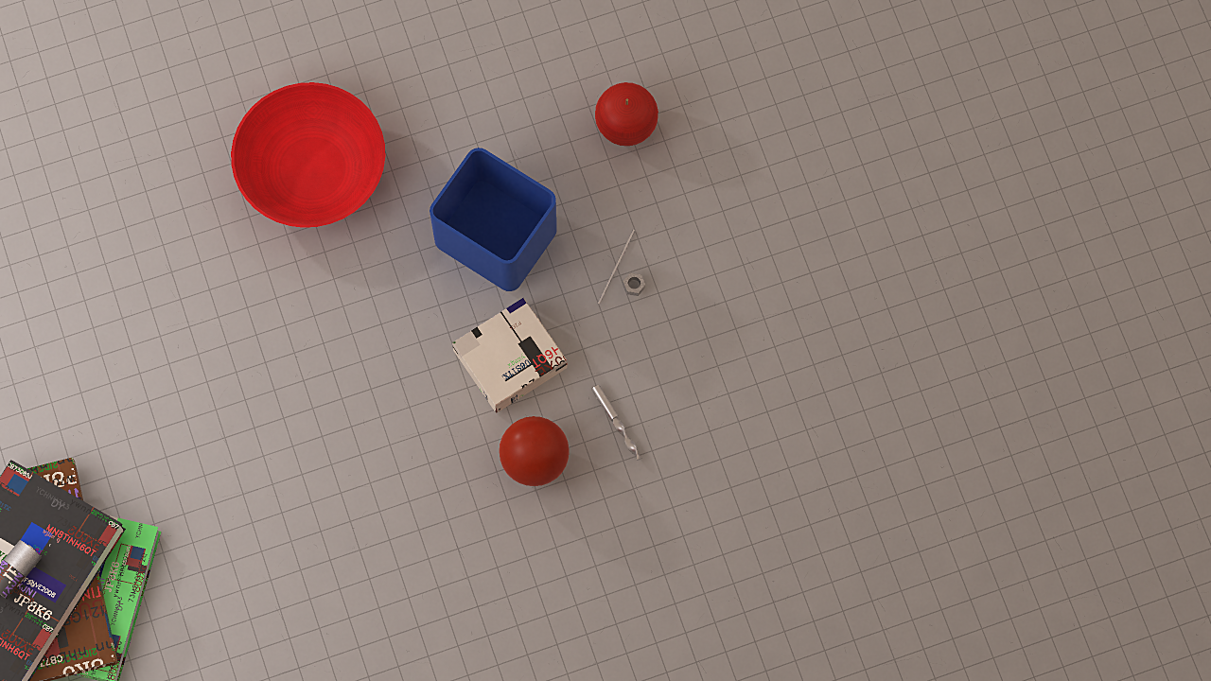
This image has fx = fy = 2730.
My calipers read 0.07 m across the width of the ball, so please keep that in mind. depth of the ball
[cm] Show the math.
True size ≈ 7.0 cm (from the question)
Opposite edges: (499, 451), (569, 451)
Apparent size = 569 − 499 = 70 px
Distance from the camera = focal length × true size ÷ apparent size = 2730 × 7.0 ÷ 70 = 273.0 cm
